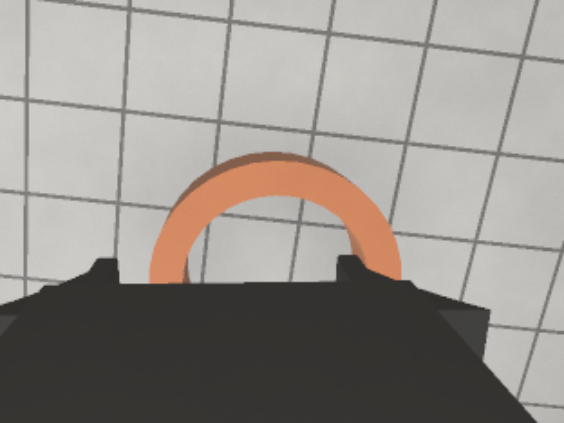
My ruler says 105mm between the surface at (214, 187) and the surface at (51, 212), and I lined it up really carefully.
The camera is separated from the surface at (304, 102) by 252mm.
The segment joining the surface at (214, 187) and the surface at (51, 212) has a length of 105mm.
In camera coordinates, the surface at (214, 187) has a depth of 227mm.
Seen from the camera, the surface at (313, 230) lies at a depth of 274mm.
